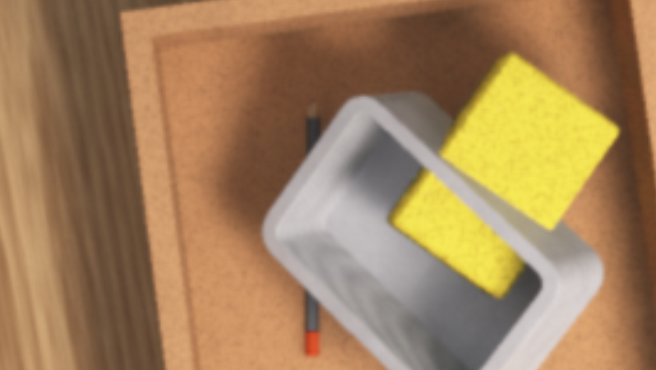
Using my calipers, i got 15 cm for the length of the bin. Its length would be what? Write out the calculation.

Real span = 15.0 cm (your figure)
Answer: 15.0 cm
